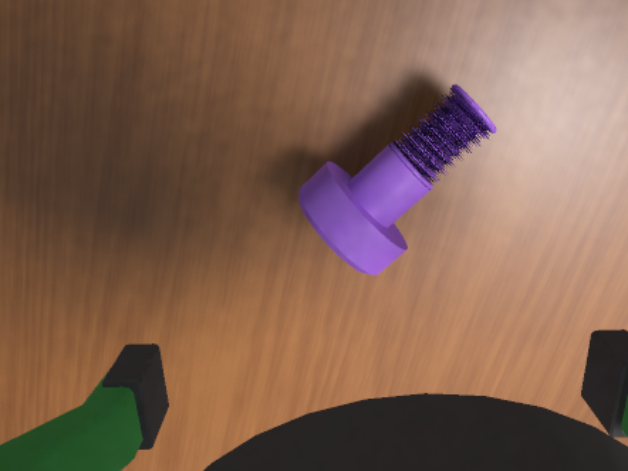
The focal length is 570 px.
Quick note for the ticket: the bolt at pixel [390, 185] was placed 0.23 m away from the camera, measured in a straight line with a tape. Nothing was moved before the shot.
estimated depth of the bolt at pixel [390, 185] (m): 0.23
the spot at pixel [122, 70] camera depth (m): 0.25
